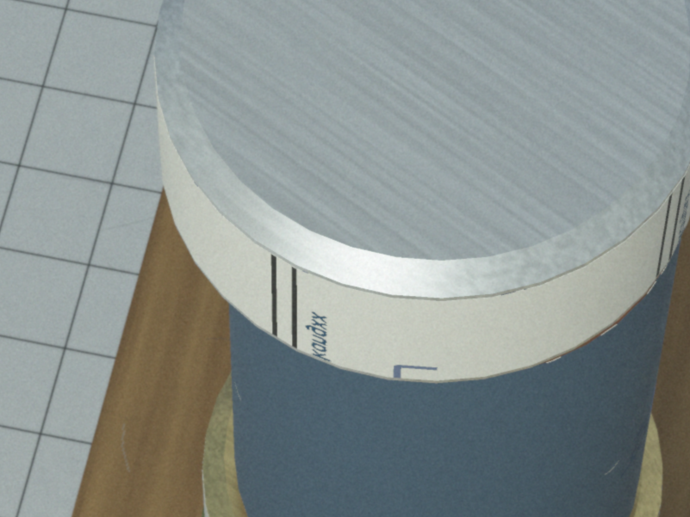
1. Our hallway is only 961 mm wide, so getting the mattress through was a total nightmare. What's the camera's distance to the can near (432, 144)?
The depth is 572 mm.
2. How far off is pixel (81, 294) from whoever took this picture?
It's about 1596 mm away.
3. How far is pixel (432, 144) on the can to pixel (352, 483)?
They're about 87 mm apart.
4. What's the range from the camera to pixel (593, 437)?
That's 635 mm.
